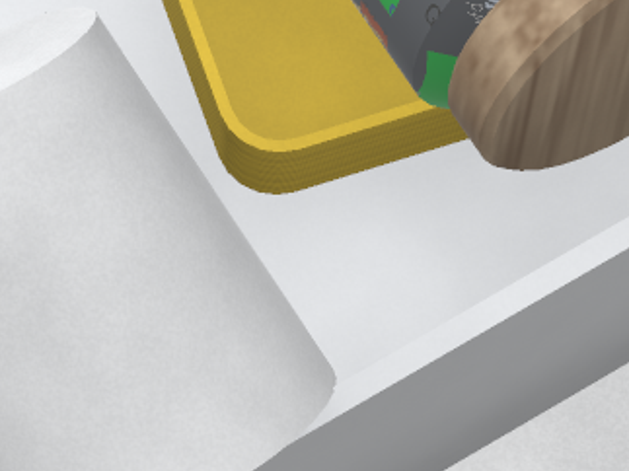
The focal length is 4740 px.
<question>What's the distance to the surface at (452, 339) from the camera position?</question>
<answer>0.875 m.</answer>
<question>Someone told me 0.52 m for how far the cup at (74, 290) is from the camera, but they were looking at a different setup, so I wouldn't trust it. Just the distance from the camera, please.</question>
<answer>0.84 m.</answer>
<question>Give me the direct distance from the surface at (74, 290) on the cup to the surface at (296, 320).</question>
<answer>0.052 m.</answer>
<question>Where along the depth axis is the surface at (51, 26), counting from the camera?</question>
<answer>0.865 m.</answer>
